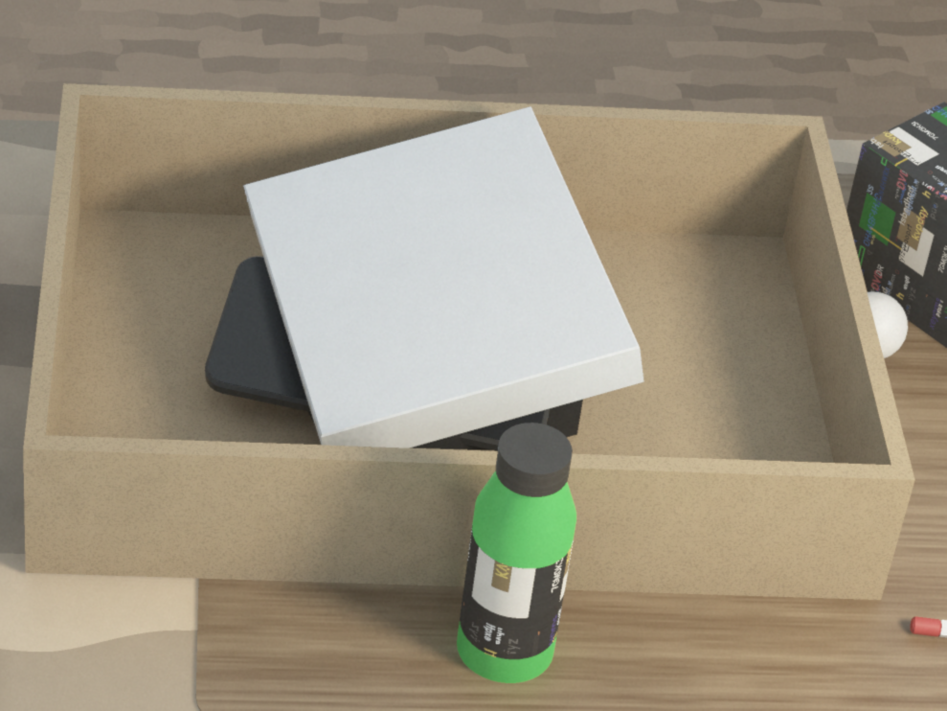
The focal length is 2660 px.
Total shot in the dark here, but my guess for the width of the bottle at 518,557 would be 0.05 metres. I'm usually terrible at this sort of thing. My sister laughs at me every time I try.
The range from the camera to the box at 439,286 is 1.21 metres.
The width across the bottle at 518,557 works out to 0.04 metres.
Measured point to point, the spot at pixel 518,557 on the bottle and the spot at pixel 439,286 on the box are 0.17 metres apart.
